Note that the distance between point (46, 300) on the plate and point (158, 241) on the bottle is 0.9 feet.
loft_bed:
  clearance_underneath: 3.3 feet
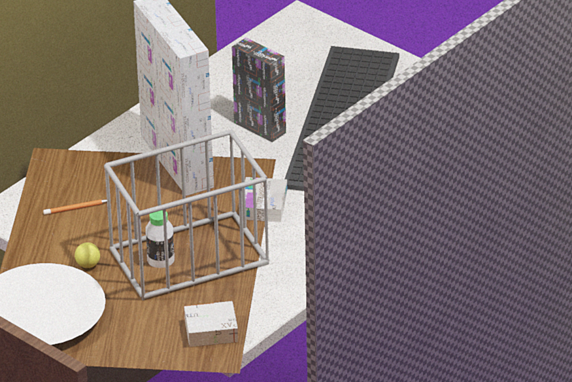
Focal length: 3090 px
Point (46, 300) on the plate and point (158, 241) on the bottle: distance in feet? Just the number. 0.9
